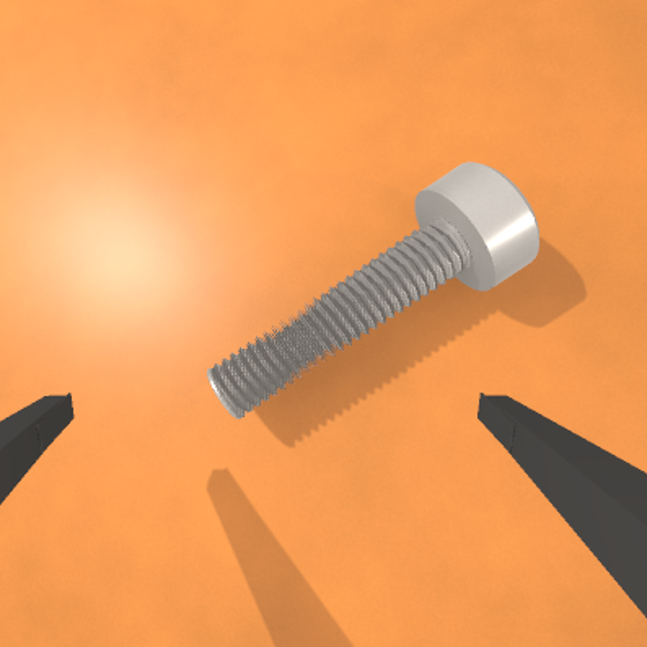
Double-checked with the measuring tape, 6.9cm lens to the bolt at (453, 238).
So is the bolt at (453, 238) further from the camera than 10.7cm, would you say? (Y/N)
N.
